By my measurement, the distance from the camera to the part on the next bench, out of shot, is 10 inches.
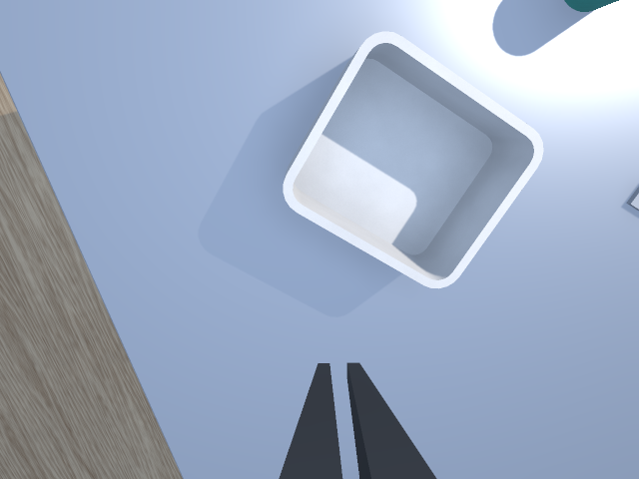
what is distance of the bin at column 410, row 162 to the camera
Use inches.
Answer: 12 inches
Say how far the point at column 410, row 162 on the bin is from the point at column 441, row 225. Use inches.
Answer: 2 inches
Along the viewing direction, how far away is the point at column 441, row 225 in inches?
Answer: 13 inches
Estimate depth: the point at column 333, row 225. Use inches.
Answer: 10 inches
